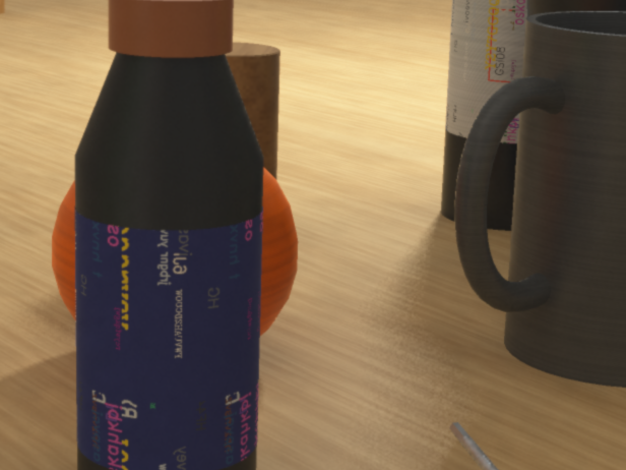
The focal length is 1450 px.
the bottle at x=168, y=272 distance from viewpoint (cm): 34
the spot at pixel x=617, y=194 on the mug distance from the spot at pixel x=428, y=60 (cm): 73
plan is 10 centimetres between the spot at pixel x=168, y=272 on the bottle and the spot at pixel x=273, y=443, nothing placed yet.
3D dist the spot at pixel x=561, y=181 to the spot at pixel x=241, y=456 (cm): 15
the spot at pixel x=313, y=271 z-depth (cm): 58
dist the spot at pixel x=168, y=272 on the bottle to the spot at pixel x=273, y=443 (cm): 9
